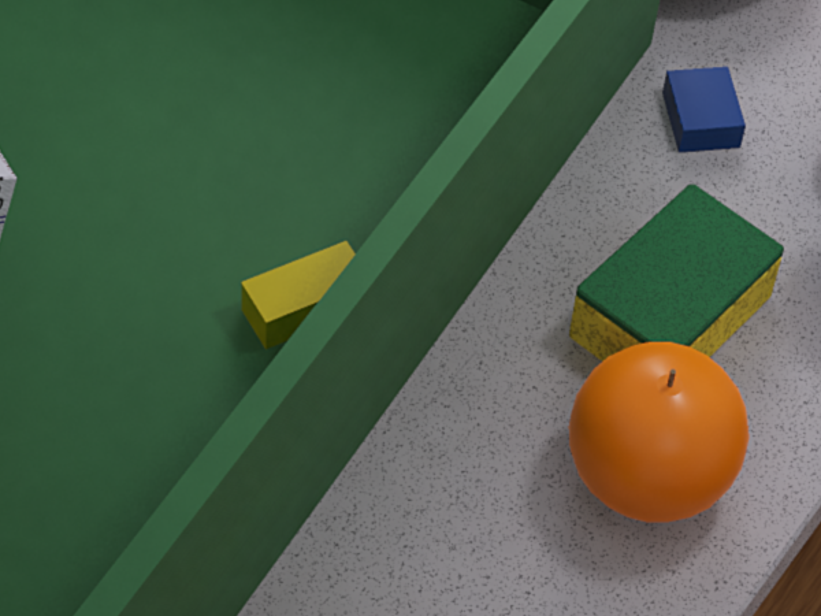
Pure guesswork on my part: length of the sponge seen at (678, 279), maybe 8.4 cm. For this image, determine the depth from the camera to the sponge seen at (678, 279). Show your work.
True size ≈ 9.5 cm
Opposite edges: (602, 360), (748, 221)
Size in the image = √((748 - 602)² + (360 - 221)²) = 202 px
Focal length ≈ 2430 px
Distance = focal length · true size / size in the image = 2430 · 9.5 / 202 = 114.3 cm
